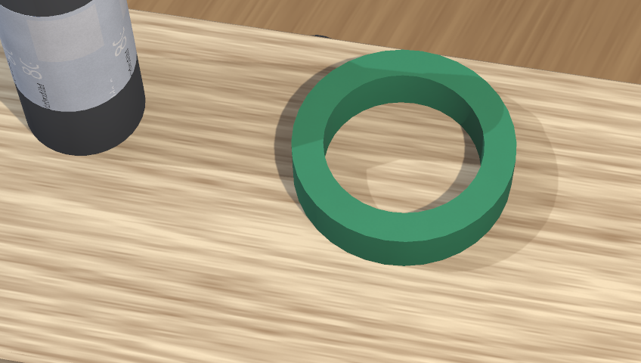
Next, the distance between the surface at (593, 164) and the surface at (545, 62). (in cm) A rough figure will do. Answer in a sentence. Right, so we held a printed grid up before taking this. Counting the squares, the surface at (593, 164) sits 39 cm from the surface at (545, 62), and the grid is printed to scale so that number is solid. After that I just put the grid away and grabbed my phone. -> The surface at (593, 164) and the surface at (545, 62) are 39 cm apart.
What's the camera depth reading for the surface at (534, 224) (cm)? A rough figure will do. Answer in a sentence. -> The camera is separated from the surface at (534, 224) by 87 cm.
